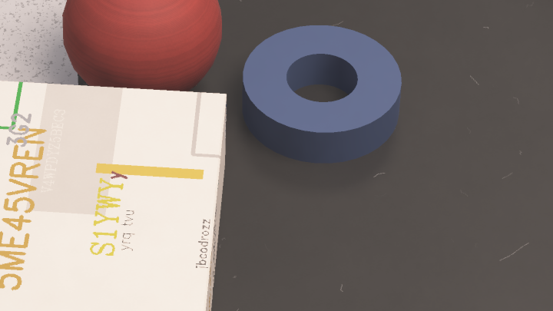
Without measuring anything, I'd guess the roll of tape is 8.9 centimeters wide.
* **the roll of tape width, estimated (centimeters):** 7
